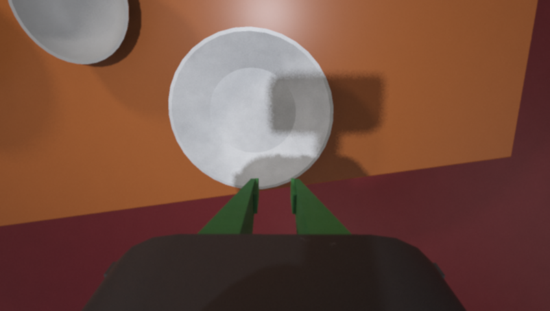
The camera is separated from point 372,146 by 11.2 in.
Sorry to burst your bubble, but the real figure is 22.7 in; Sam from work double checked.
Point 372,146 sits 22.7 in from the camera.
